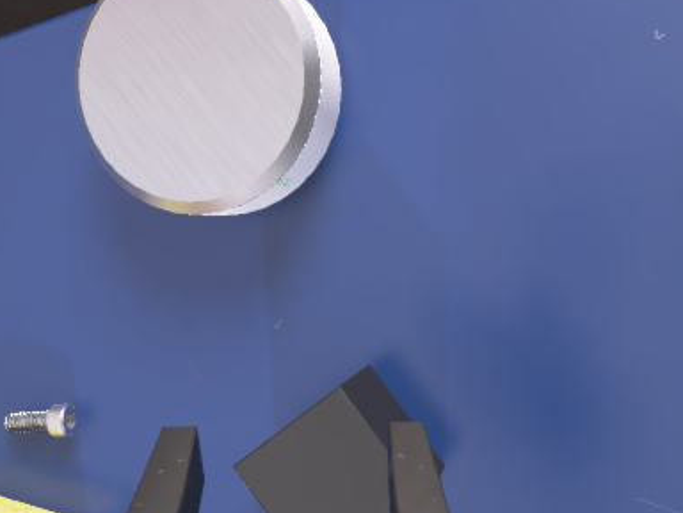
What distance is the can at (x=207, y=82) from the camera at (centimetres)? Around 28.8 cm
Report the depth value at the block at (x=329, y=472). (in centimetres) Around 27.3 cm
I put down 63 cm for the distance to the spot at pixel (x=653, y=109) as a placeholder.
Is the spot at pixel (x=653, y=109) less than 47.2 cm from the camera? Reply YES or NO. YES
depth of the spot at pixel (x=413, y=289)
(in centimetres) Around 31 cm
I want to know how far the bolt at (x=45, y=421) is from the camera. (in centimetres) Around 33.6 cm
